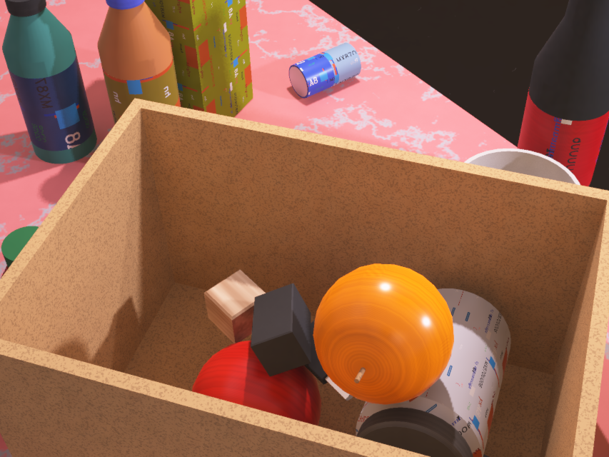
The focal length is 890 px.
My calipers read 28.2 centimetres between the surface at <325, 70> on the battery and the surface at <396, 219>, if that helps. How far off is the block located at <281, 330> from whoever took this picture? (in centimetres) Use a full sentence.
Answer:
The block located at <281, 330> has a depth from the camera of 46.7 centimetres.
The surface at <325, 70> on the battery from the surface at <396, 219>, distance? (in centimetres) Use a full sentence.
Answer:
The 3D distance between the surface at <325, 70> on the battery and the surface at <396, 219> comes to 28.2 centimetres.
